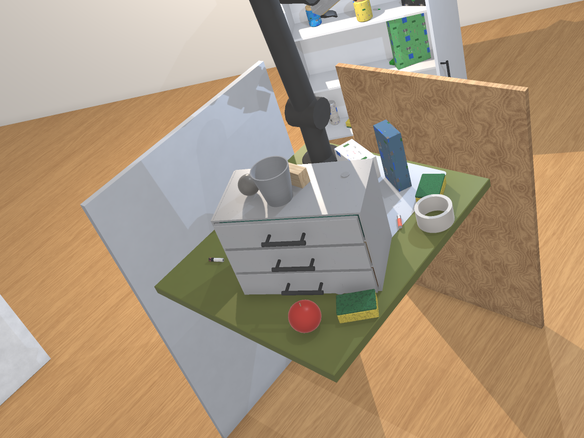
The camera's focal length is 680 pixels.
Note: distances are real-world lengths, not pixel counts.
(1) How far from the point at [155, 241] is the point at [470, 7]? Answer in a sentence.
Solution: That's roughly 3 metres.
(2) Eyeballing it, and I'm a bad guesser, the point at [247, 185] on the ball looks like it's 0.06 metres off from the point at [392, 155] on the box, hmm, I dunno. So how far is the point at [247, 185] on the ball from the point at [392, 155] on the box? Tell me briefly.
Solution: Close to 0.44 metres.
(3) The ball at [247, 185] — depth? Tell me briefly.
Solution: Somewhere near 1.59 metres.
